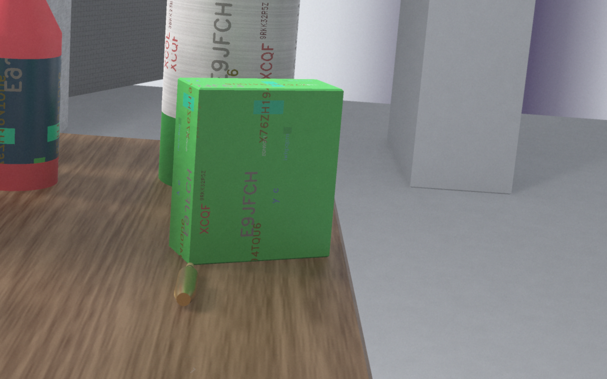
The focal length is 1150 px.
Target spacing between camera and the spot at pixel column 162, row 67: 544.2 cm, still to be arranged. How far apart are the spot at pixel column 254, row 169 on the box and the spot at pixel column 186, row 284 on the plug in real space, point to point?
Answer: About 7.6 cm.
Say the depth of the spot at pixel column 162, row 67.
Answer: About 515.6 cm.
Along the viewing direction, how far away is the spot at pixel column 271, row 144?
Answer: About 52.2 cm.
